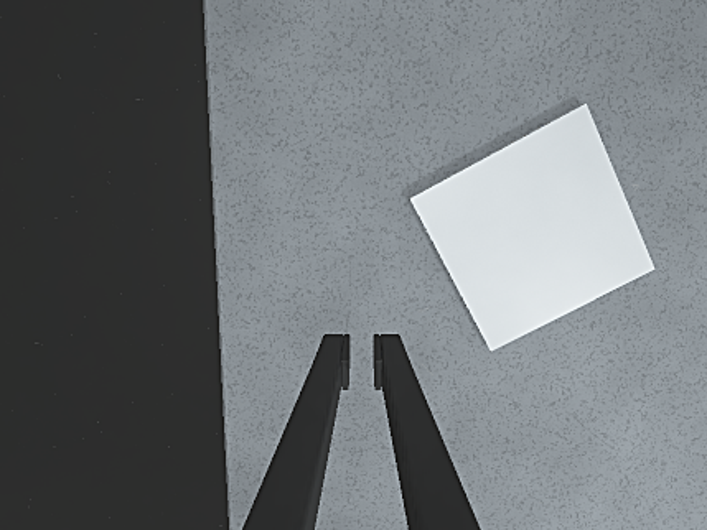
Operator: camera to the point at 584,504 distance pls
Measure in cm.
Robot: 27.1
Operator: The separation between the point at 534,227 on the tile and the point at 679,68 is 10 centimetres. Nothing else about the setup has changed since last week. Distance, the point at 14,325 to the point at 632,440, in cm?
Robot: 102.2
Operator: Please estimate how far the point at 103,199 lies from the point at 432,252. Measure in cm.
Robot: 75.4
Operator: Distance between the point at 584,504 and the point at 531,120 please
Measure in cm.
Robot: 22.7
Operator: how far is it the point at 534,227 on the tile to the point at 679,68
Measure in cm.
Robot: 10
